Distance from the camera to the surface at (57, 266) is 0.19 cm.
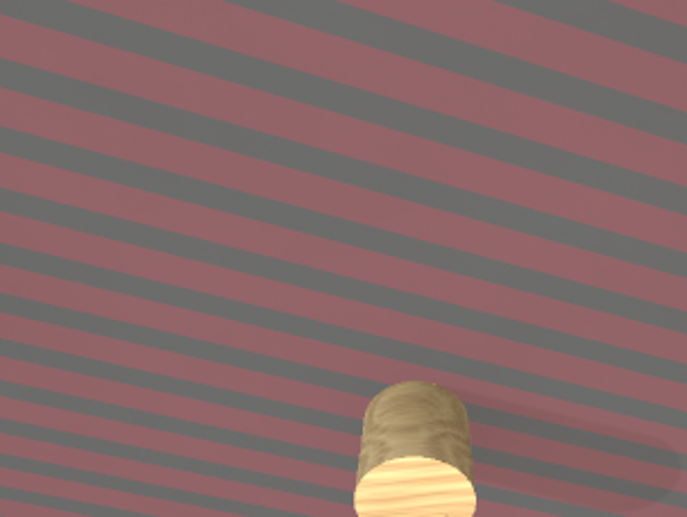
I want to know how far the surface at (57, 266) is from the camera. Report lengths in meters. 0.19 cm can't be right. It looks like about 0.19 m.
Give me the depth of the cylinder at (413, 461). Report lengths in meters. Around 0.16 m.
